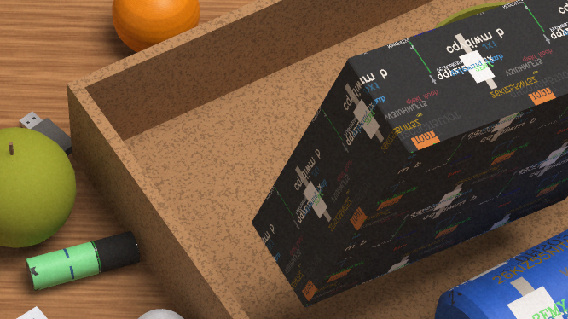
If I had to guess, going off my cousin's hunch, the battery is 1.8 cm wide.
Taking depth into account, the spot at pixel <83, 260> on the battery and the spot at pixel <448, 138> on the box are 31 cm apart.
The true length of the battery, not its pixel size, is 7.2 cm.
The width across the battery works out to 2 cm.
